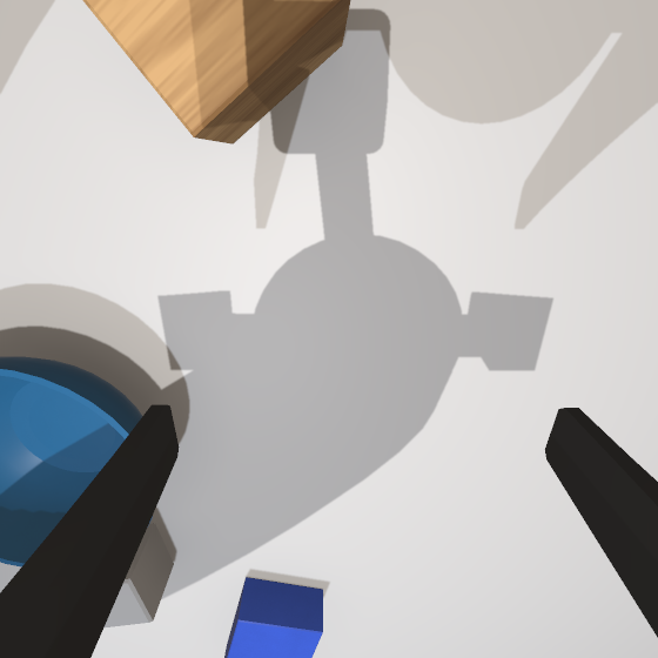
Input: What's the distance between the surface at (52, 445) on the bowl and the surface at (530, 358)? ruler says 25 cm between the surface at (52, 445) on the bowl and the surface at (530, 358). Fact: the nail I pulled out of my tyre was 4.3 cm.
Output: 25 cm
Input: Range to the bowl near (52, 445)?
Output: 20.5 cm
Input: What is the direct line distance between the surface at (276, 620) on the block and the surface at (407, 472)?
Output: 12.2 cm
